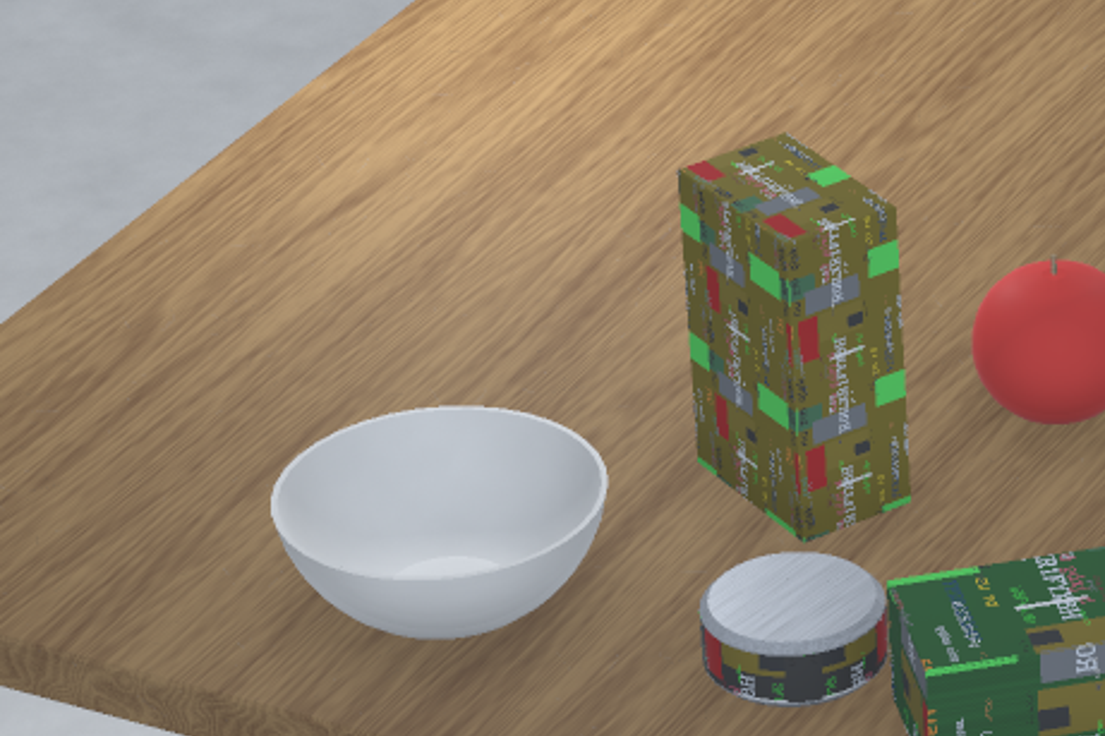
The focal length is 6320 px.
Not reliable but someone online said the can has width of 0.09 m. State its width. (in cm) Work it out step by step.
Depth ≈ 286.2 cm
Opposite edges: (701, 629), (885, 629)
Apparent span = 885 - 701 = 184 px
Actual span = depth * apparent span / focal length = 286.2 * 184 / 6320 = 8.3 cm
